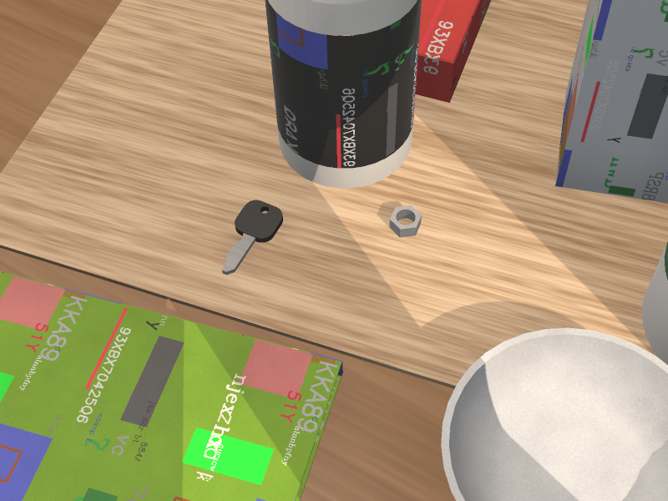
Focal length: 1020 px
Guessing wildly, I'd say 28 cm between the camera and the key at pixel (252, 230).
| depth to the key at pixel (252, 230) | 47 cm |
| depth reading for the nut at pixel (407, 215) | 47 cm |
